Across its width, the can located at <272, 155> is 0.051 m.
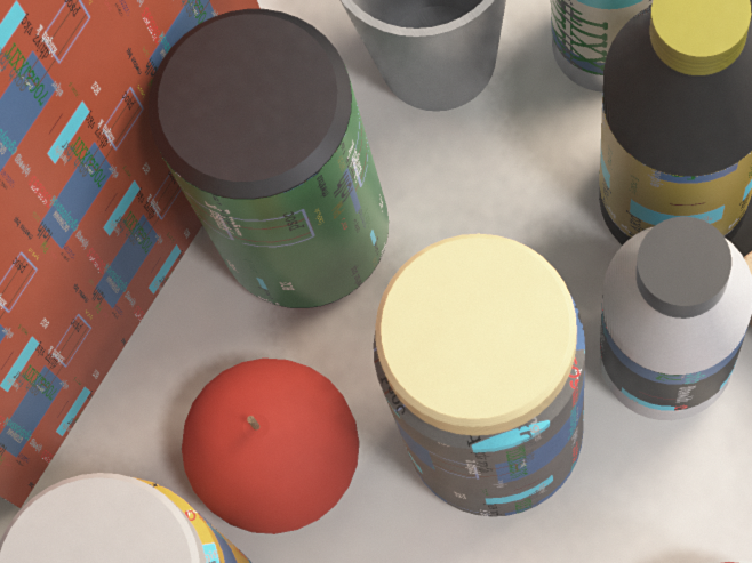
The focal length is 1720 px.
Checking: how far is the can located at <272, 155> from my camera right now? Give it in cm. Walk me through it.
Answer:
Actual size ≈ 5.1 cm (your figure)
Opposite edges: (181, 187), (365, 131)
Size in the image = sqrt((365 - 181)^2 + (187 - 131)^2) = 192 px
Distance = focal length * actual size / size in the image = 1720 * 5.1 / 192 = 45.7 cm
